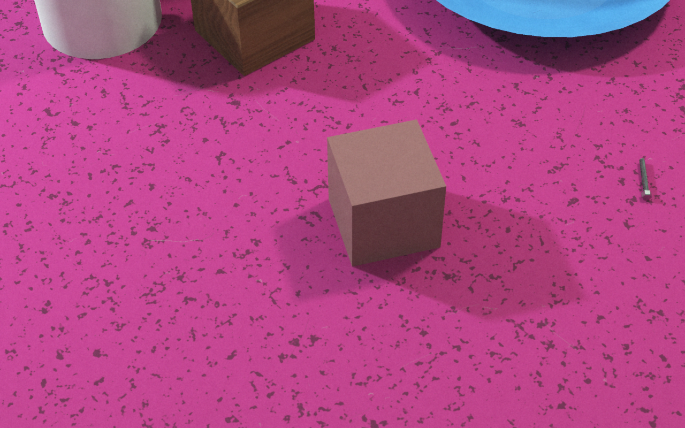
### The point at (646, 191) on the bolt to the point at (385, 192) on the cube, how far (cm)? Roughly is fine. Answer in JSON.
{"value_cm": 15}

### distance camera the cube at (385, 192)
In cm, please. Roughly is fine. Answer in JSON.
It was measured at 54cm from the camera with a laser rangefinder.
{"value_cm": 54}

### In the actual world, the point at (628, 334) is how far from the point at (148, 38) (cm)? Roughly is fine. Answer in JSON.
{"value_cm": 34}

